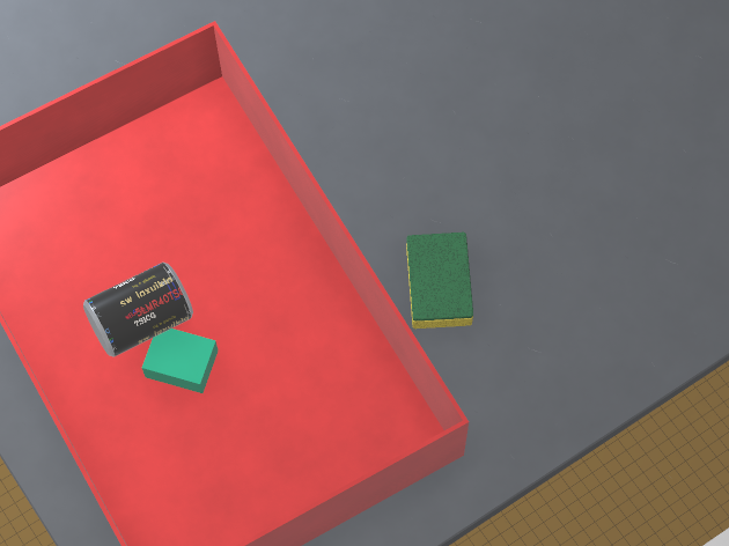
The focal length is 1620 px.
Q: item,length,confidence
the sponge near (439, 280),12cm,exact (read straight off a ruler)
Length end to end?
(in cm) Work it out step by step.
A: Real size ~ 12.0 cm (given)
So the length is 12.0 cm.
